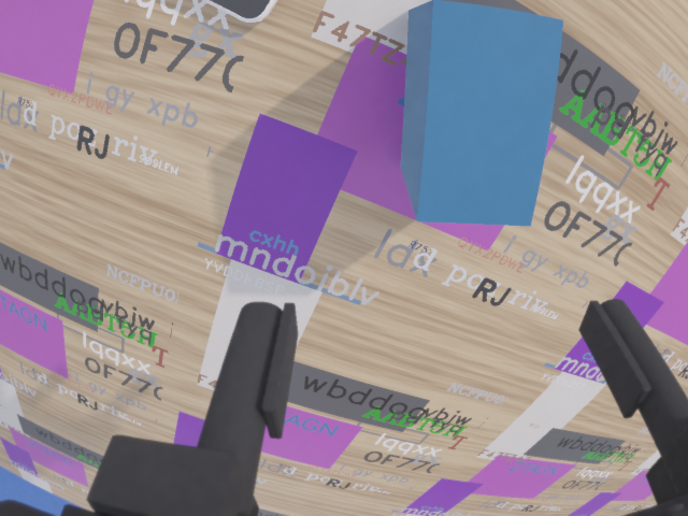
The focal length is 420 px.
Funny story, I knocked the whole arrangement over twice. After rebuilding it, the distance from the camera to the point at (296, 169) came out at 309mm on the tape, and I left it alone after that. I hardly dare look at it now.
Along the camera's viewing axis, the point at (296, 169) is 309mm out.
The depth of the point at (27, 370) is 455mm.
